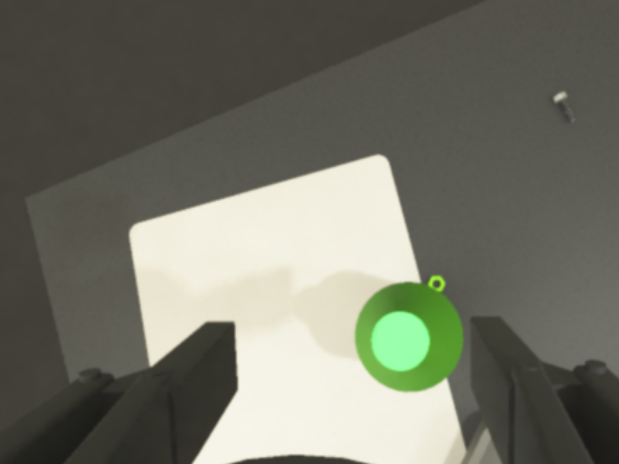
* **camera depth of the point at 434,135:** 494 millimetres
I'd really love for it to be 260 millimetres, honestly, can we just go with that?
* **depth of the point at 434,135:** 494 millimetres
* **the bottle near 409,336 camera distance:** 278 millimetres
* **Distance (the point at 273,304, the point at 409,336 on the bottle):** 246 millimetres
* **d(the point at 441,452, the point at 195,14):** 1417 millimetres
